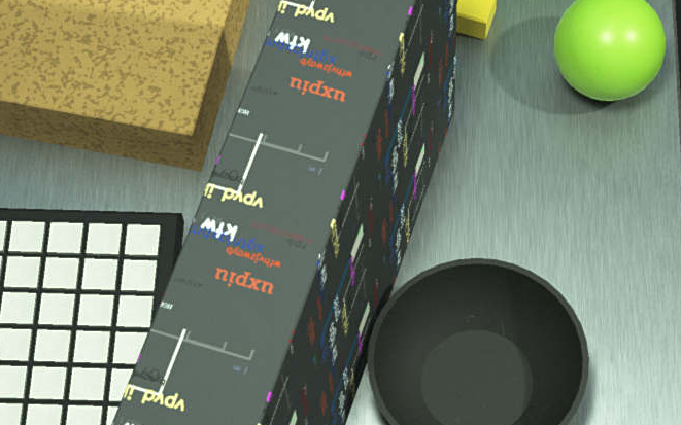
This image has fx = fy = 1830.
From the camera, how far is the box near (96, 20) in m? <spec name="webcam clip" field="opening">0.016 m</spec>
0.934 m
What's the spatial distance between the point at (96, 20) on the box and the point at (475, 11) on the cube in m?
0.194 m
